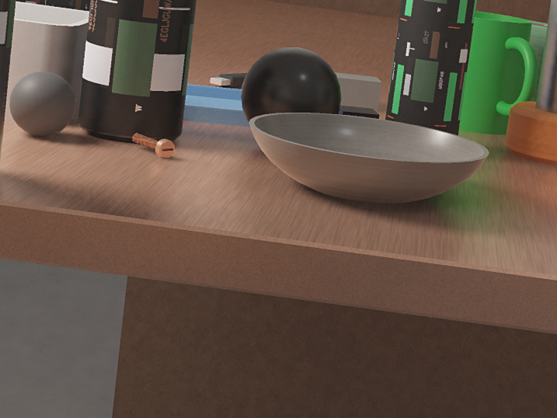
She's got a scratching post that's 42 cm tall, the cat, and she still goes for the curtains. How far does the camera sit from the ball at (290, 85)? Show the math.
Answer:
True span ≈ 6.3 cm
Opposite edges: (241, 87), (336, 77)
Apparent span = sqrt((336 - 241)^2 + (87 - 77)^2) = 96 px
Focal length ≈ 1480 px
Distance = focal length * true span / apparent span = 1480 * 6.3 / 96 = 97.1 cm
